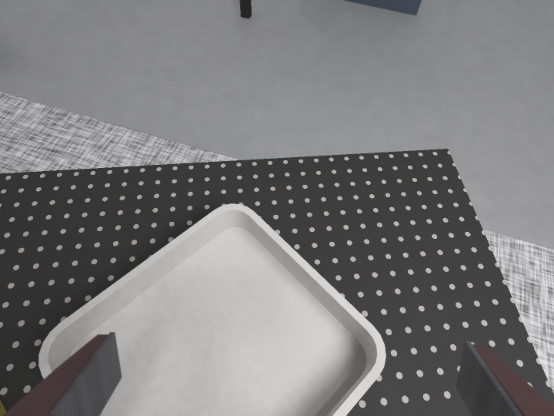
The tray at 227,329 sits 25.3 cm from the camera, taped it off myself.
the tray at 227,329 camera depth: 25.3 cm
